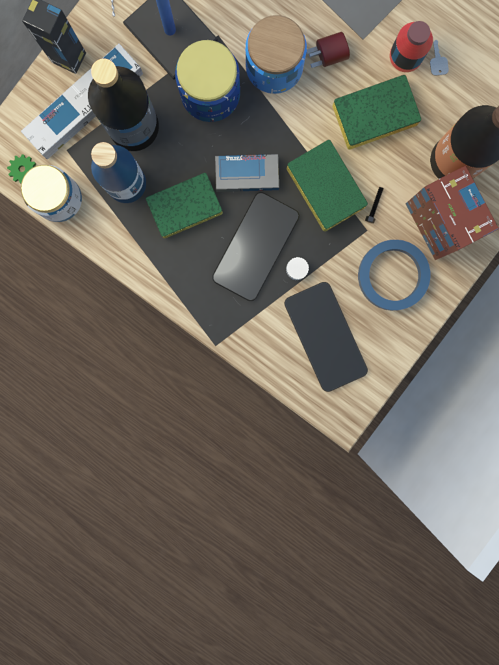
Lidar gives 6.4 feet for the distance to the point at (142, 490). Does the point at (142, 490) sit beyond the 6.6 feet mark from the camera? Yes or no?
No.
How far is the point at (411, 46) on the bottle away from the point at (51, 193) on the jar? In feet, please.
About 1.7 feet.
